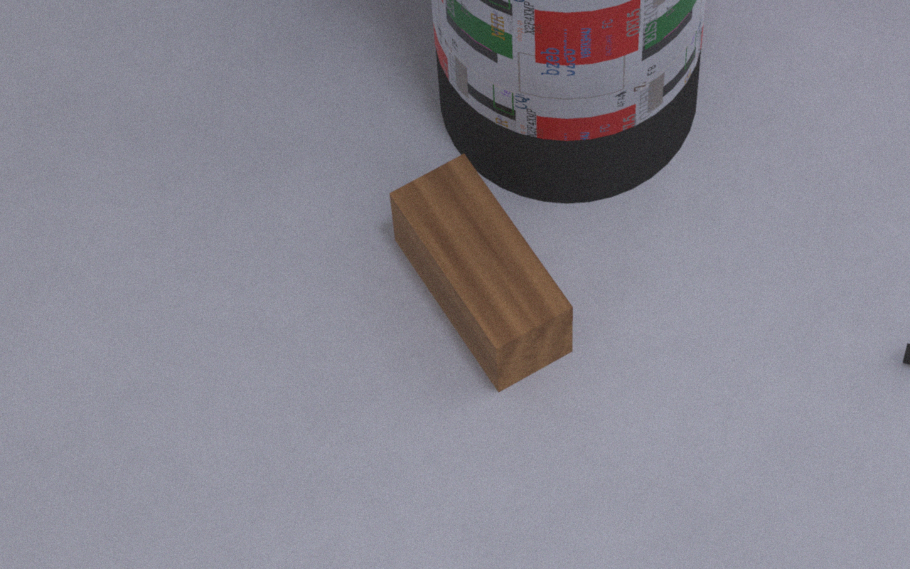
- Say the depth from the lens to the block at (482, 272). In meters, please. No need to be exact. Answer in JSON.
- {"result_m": 0.79}
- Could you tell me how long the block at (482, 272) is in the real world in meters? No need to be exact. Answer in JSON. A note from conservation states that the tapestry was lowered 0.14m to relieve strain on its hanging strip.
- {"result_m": 0.07}
